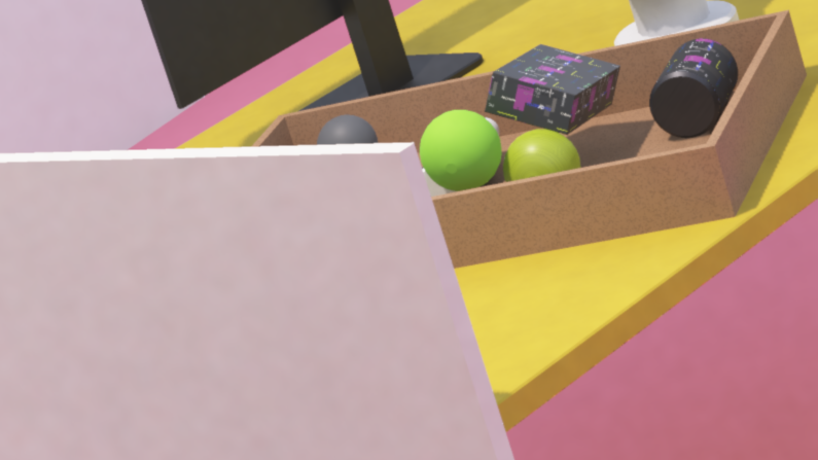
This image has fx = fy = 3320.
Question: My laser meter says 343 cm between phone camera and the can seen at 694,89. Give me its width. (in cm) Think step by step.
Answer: Distance from the camera = 343.0 cm (given)
Endpoints: (664, 70), (723, 106)
Apparent size = sqrt((723 - 664)**2 + (106 - 70)**2) = 69 px
Physical size = distance from the camera * apparent size / focal length = 343.0 * 69 / 3320 = 7.1 cm
